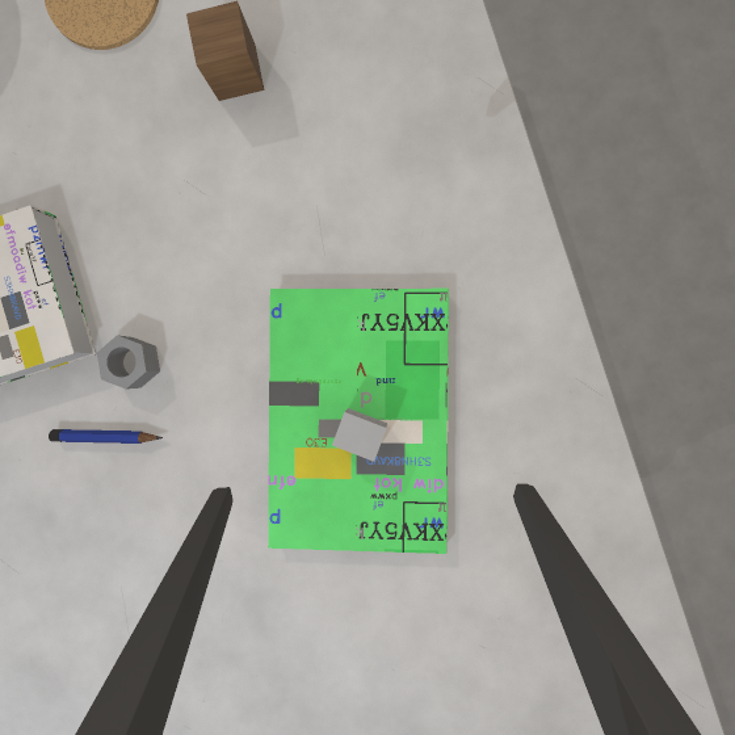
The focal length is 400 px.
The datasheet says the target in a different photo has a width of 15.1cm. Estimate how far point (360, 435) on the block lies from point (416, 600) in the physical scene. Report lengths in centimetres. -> 15.6cm.
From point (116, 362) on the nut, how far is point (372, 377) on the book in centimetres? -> 21.6cm.
